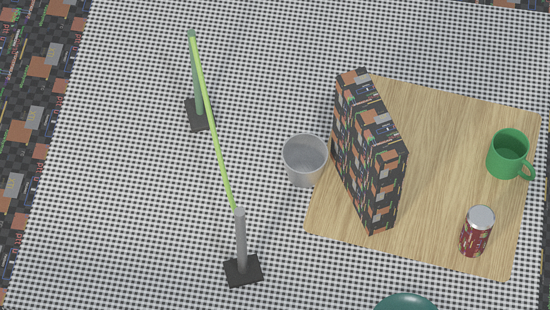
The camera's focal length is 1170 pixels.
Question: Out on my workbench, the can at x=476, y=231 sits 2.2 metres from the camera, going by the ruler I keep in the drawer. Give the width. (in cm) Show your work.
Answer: Distance from the camera = 220.0 cm (from the question)
Edges: (463, 226), (489, 235)
Apparent size = sqrt((489 - 463)**2 + (235 - 226)**2) = 28 px
Actual size = distance from the camera * apparent size / focal length = 220.0 * 28 / 1170 = 5.3 cm
